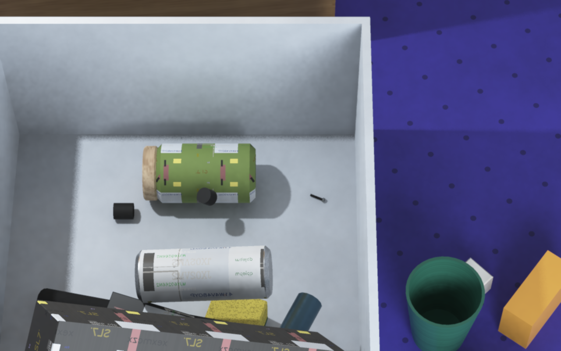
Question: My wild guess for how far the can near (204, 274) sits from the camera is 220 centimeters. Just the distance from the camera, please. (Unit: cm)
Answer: about 172 centimeters

